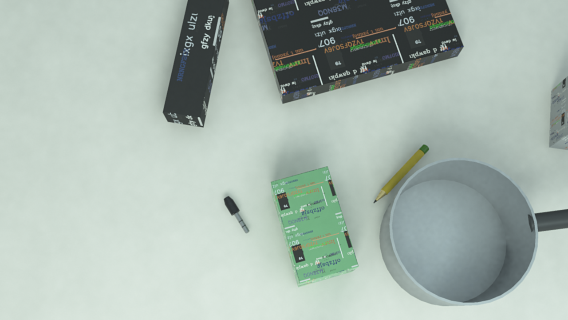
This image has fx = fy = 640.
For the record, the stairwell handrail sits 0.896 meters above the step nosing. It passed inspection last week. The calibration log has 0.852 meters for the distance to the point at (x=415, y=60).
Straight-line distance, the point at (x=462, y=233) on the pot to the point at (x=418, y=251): 0.062 meters.
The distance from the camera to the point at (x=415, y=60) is 0.852 meters.
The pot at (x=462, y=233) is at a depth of 0.818 meters.
